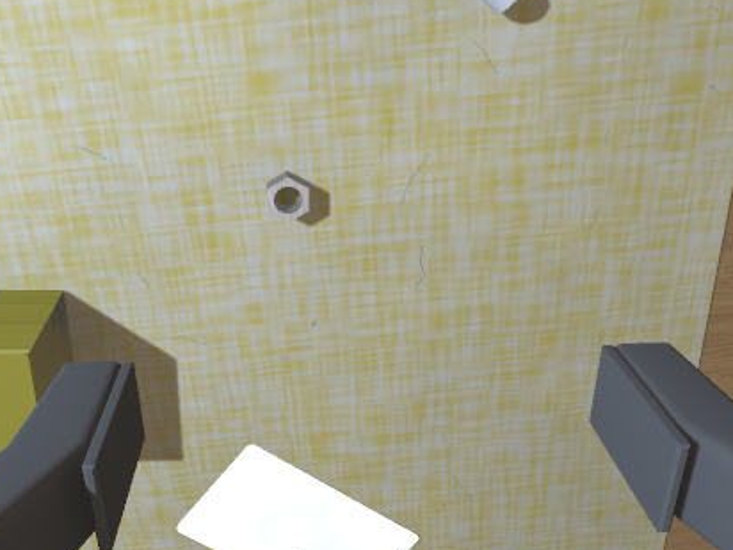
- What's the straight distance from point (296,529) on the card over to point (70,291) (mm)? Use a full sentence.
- Taking depth into account, point (296,529) on the card and point (70,291) are 133 millimeters apart.
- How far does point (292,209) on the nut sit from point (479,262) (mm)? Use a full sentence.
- The direct distance between point (292,209) on the nut and point (479,262) works out to 66 millimeters.
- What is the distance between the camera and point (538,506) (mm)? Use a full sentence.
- Point (538,506) is at a depth of 303 millimeters.
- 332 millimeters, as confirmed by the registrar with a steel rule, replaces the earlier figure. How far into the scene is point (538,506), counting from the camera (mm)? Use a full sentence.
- The distance from the camera to point (538,506) is 332 millimeters.
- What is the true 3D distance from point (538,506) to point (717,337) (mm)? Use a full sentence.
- A straight line from point (538,506) to point (717,337) would be 1210 millimeters long.
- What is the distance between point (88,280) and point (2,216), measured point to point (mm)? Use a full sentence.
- In the real scene, point (88,280) and point (2,216) are separated by 36 millimeters, point to point.
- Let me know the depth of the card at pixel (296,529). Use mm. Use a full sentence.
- The range from the camera to the card at pixel (296,529) is 322 millimeters.
